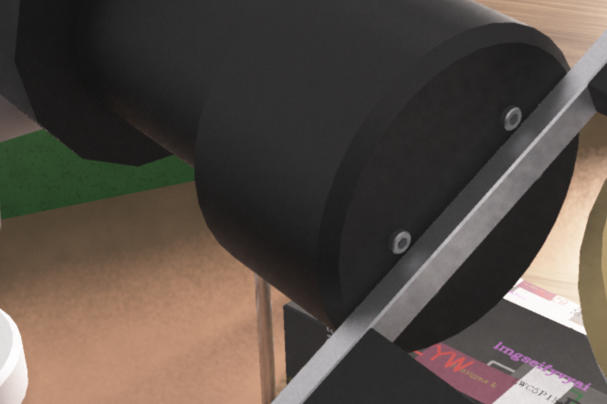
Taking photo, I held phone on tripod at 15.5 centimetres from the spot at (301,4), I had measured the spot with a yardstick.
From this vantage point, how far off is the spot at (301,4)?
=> 15.5 centimetres.
